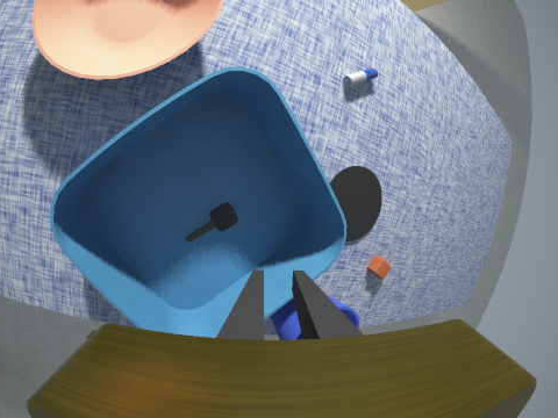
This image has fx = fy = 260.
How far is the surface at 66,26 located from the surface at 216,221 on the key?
approx. 24.8 cm

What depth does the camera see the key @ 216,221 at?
approx. 24.9 cm

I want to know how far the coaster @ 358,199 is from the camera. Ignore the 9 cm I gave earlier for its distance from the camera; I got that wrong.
approx. 32 cm

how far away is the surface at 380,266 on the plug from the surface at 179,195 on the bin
approx. 28.5 cm

